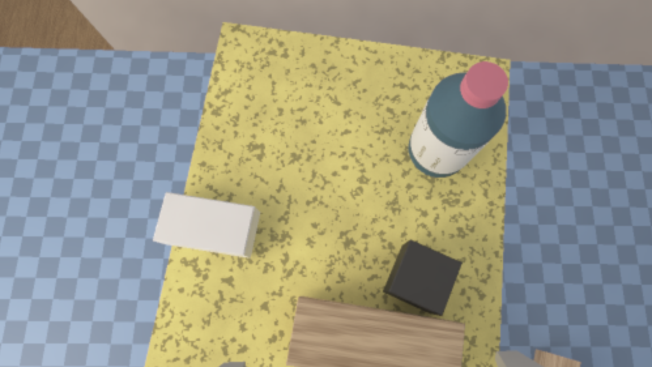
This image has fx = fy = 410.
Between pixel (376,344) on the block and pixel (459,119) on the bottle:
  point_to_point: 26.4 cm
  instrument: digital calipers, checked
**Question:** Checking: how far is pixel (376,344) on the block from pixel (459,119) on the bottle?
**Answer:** 26.4 cm

